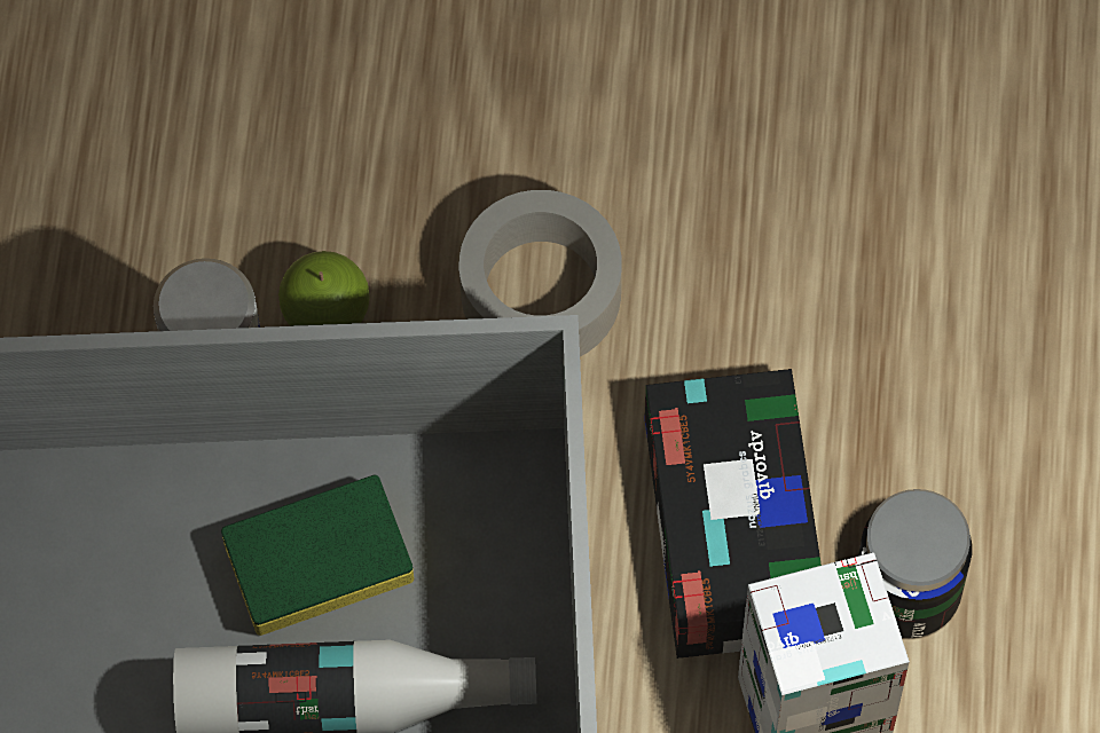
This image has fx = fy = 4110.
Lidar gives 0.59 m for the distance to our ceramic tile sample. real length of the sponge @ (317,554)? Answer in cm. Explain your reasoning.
Depth ≈ 268.5 cm
Endpoints: (237, 582), (397, 526)
Span in the image = √((397 - 237)² + (582 - 526)²) = 170 px
Actual span = depth · span in the image / focal length = 268.5 · 170 / 4110 = 11.1 cm
